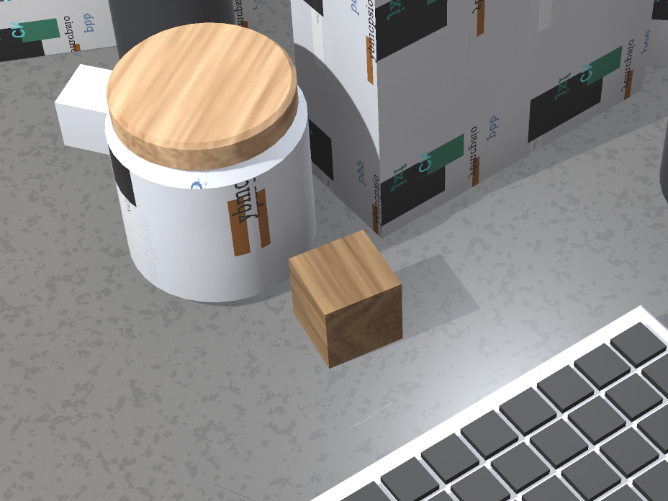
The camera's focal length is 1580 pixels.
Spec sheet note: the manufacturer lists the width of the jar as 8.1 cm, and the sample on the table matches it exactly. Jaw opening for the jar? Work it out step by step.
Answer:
Real size ≈ 8.1 cm, as given
So the width is 8.1 cm.
